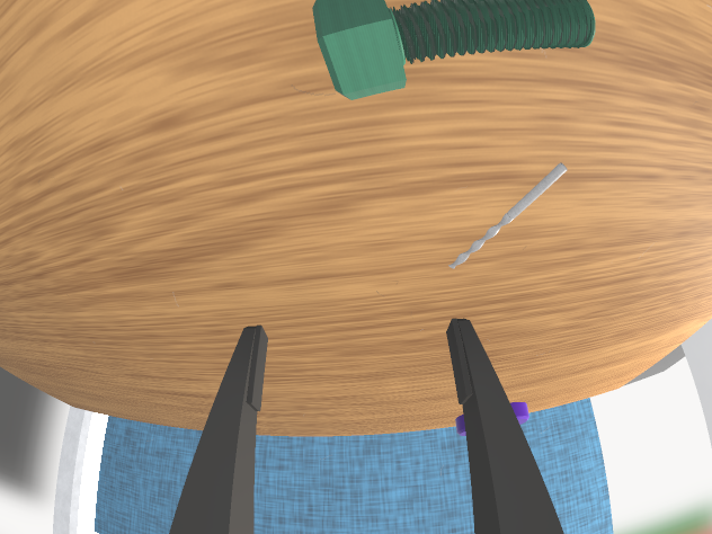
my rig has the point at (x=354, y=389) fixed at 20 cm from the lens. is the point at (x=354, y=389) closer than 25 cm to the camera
Yes
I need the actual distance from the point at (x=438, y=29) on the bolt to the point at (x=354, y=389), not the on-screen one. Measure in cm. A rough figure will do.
20 cm
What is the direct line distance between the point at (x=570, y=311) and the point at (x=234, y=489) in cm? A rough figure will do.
15 cm
